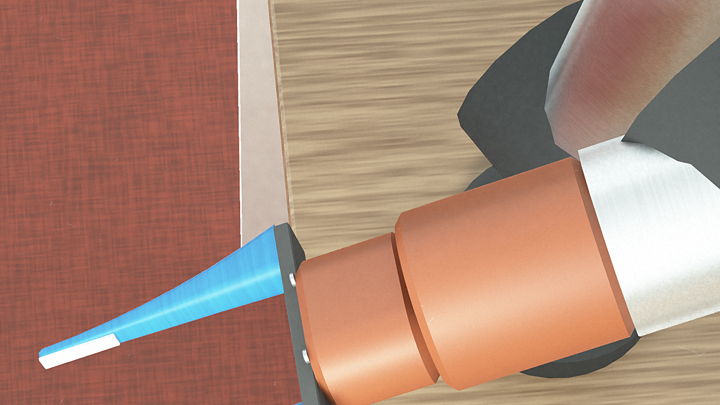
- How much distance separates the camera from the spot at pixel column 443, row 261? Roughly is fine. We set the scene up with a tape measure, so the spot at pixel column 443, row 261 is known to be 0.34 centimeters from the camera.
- It looks closer to 71 centimeters, so I'd double-check that 0.34 centimeters.
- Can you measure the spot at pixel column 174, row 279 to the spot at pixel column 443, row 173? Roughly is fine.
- Approx. 78 centimeters
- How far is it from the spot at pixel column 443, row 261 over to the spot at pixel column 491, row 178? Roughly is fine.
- Approx. 39 centimeters
